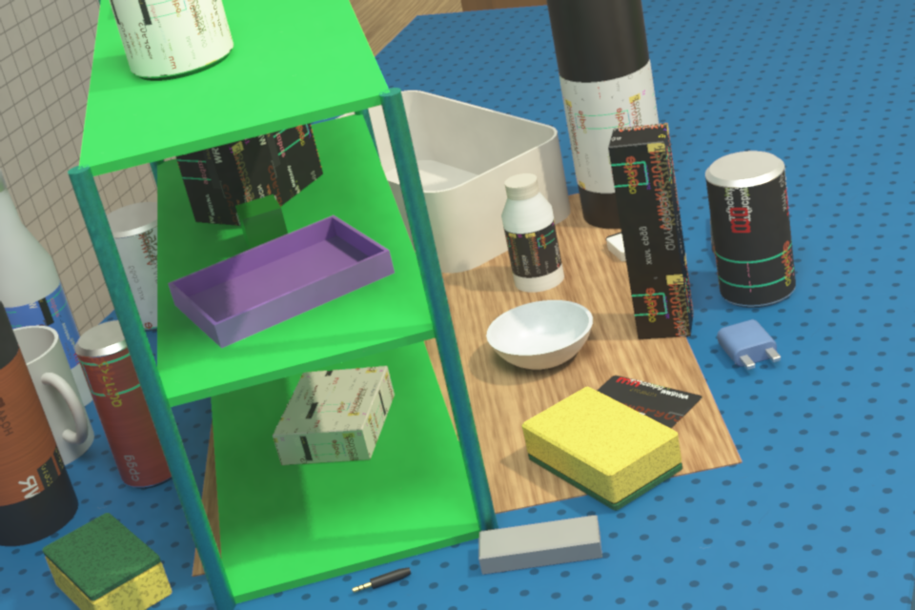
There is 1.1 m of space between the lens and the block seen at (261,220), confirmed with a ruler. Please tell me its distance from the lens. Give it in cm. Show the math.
Depth ≈ 110.0 cm (as stated)
No estimate is needed, so the answer is 110.0 cm.
